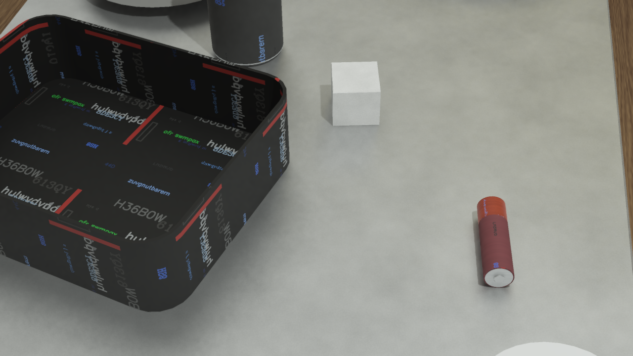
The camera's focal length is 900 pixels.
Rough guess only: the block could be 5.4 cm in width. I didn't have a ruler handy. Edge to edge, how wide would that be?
Somewhere near 4 cm.

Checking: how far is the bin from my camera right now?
The bin sits about 72.2 cm away.

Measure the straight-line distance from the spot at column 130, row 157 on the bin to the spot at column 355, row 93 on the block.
roughly 18.9 cm

